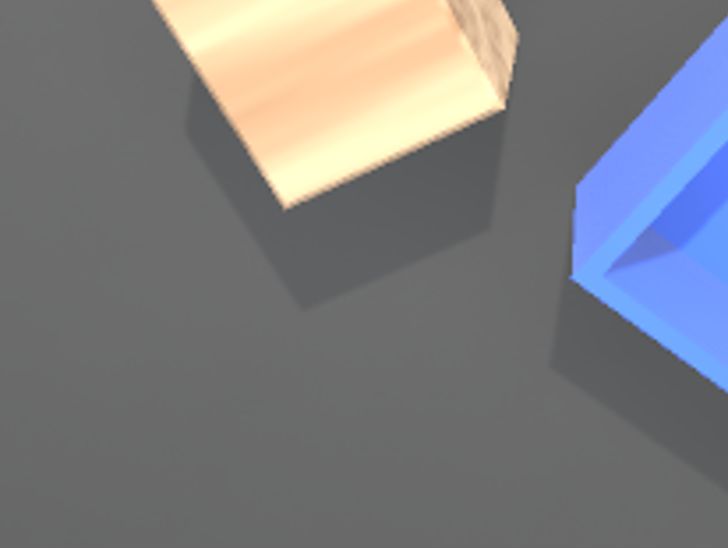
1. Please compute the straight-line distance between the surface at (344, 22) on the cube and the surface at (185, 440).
~4.3 in
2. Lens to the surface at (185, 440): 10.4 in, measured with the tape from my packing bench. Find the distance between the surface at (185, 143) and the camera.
The depth is 9.3 in.
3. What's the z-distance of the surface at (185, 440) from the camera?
The camera is 10.4 in from the surface at (185, 440).
